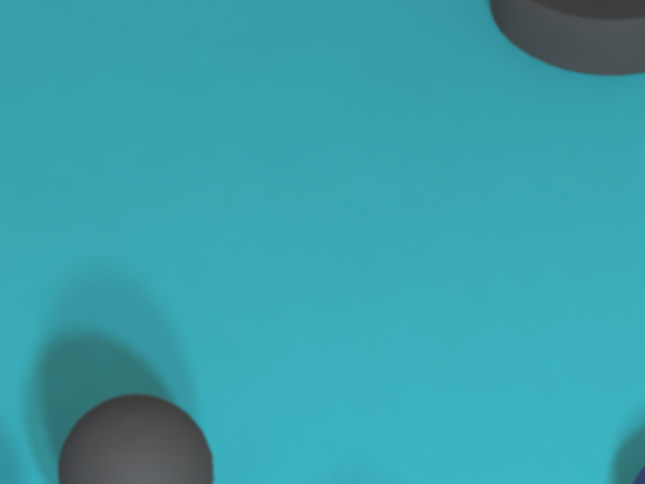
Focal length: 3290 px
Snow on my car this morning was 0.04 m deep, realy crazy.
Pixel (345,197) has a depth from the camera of 1.6 m.
